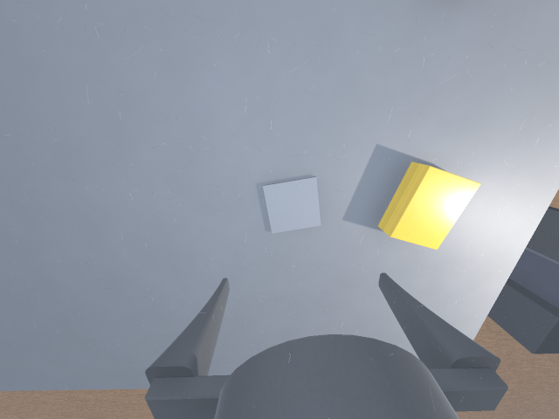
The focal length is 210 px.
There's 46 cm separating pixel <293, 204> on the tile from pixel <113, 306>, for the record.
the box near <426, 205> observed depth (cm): 35
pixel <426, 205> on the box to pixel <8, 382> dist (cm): 107
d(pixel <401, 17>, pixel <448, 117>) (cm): 17
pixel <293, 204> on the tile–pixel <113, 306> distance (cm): 46
